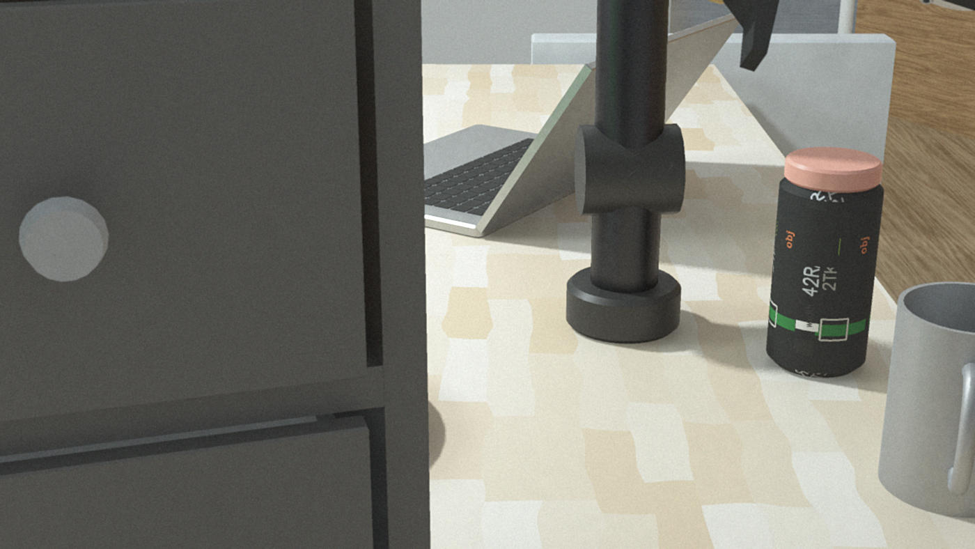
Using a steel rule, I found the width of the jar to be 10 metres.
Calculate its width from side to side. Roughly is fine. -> 10 metres can't be right. It looks like about 0.07 metres.
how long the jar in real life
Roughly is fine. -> 0.16 metres
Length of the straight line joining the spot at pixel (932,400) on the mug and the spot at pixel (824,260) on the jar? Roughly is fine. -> 0.17 metres
